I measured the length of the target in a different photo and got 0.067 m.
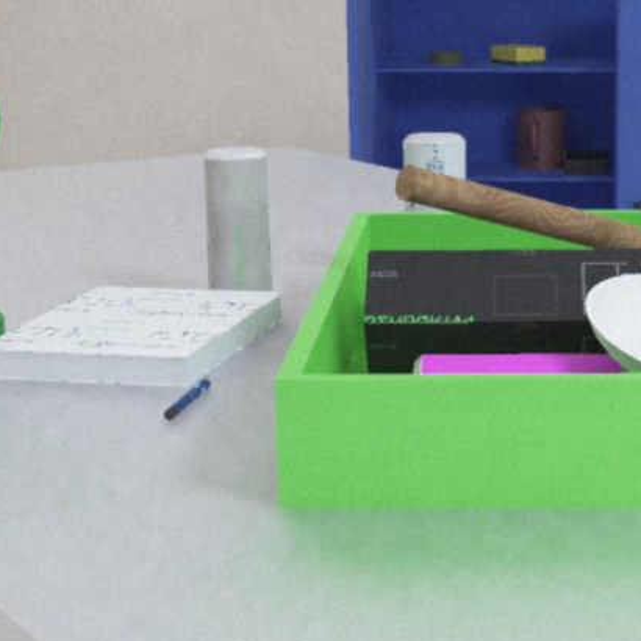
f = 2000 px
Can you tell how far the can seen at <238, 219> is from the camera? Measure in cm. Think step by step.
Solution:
Real span ≈ 5.1 cm
Endpoints: (207, 220), (269, 218)
Span in the image = √((269 − 207)² + (220 − 218)²) = 62 px
Distance = focal length × real span ÷ span in the image = 2000 × 5.1 ÷ 62 = 164.5 cm
